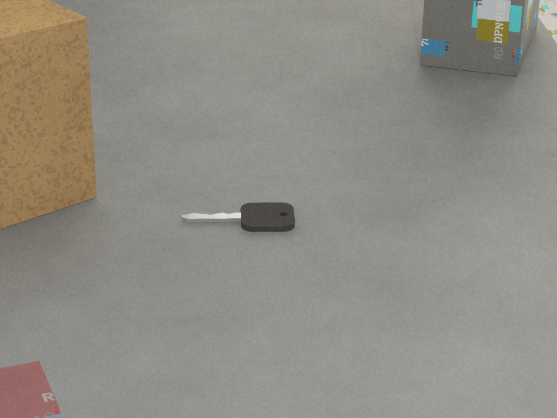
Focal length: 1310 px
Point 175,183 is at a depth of 687 millimetres.
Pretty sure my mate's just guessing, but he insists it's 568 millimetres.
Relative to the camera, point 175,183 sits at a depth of 687 millimetres.
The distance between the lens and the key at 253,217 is 647 millimetres.
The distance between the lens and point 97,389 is 518 millimetres.
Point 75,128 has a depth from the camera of 646 millimetres.
